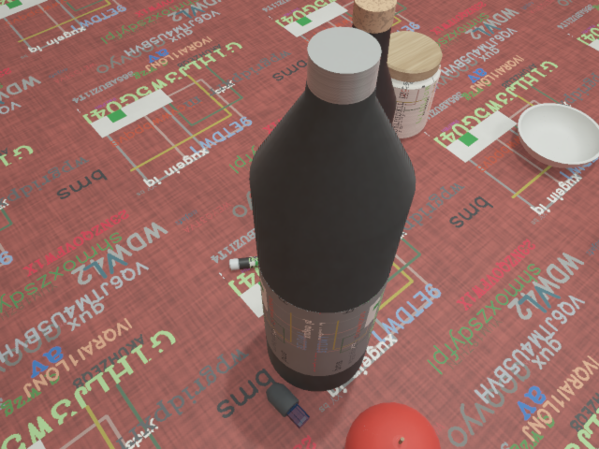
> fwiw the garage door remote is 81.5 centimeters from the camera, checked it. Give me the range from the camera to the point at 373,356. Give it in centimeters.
46.4 centimeters
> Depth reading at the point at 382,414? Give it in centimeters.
37.8 centimeters
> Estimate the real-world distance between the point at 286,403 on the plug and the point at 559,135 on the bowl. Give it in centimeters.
44.1 centimeters
